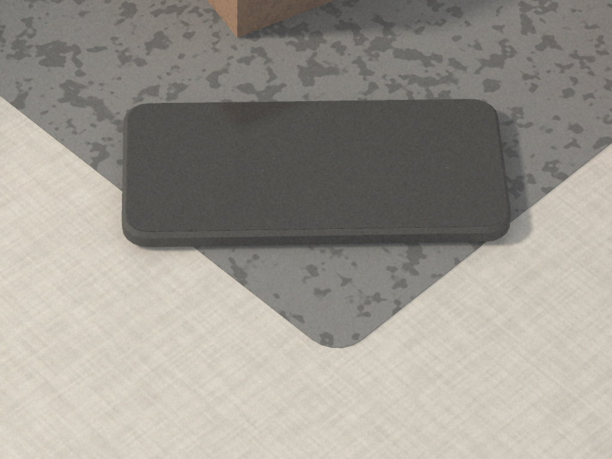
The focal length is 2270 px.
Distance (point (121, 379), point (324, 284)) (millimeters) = 87
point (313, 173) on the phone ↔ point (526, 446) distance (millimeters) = 145
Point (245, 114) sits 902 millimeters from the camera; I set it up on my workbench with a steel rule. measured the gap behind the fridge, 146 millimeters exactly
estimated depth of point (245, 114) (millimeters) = 902
